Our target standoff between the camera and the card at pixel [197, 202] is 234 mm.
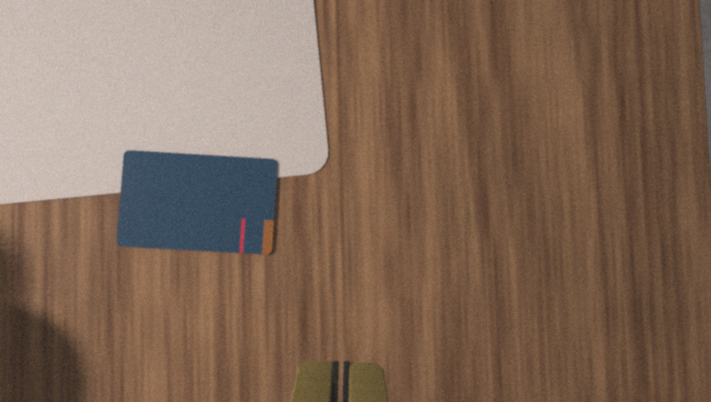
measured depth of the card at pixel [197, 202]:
286 mm.
